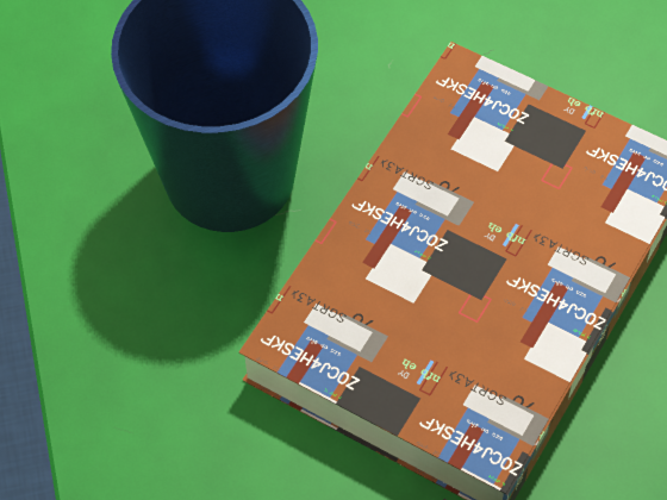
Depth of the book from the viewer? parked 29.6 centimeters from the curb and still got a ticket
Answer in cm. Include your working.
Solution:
Actual size: about 13.7 cm
Endpoints: (345, 196), (603, 343)
Size in pixels = sqrt((603 - 345)^2 + (343 - 196)^2) = 297 px
Focal length: about 1820 px
Distance from the camera = focal length * actual size / size in pixels = 1820 * 13.7 / 297 = 84.0 cm
